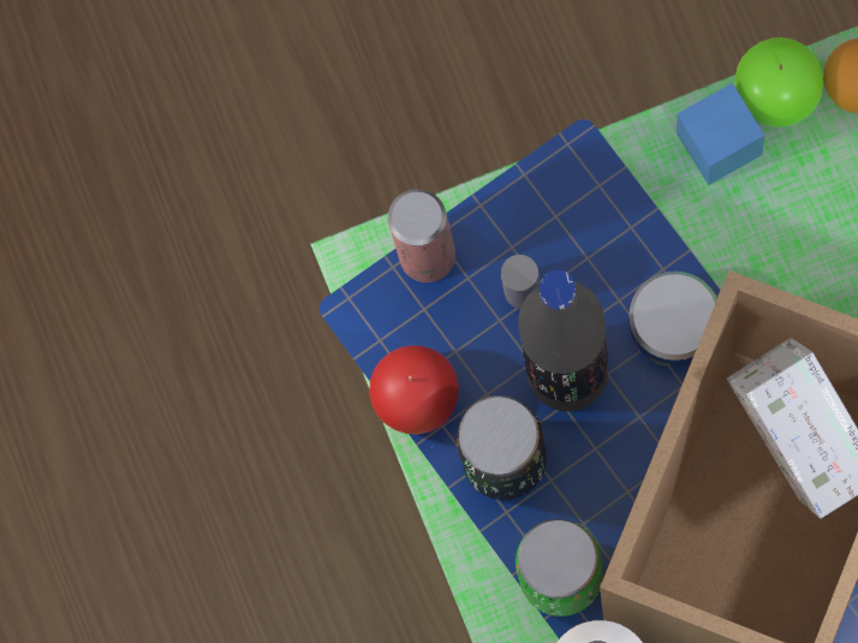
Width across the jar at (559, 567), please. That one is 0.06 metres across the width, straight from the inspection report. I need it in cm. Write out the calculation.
True span = 6.0 cm (your figure)
There's nothing to calculate: the width is 6.0 cm.
